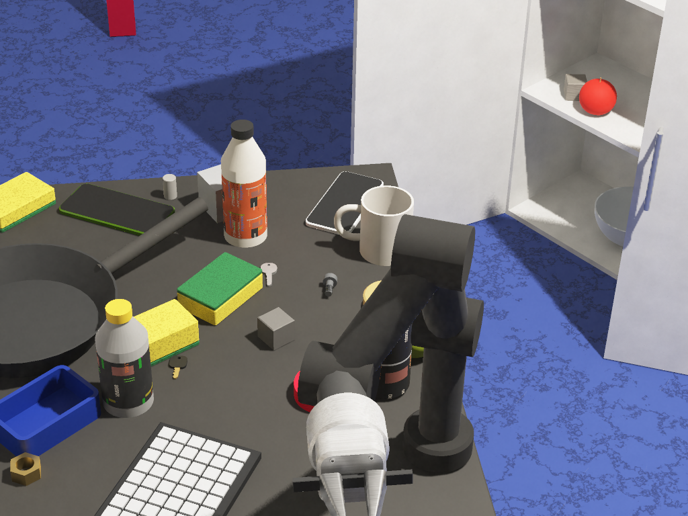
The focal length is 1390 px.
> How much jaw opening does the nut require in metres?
0.03 m
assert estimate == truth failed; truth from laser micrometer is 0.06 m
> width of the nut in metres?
0.06 m
